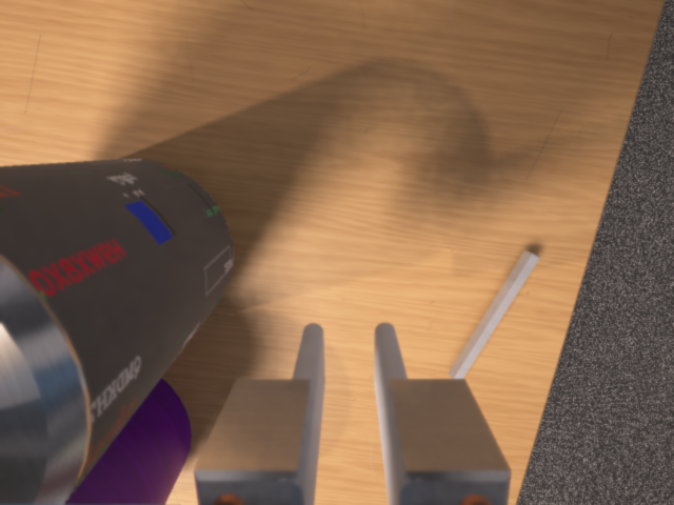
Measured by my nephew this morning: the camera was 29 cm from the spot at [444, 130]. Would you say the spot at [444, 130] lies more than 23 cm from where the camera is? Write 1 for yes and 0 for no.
1
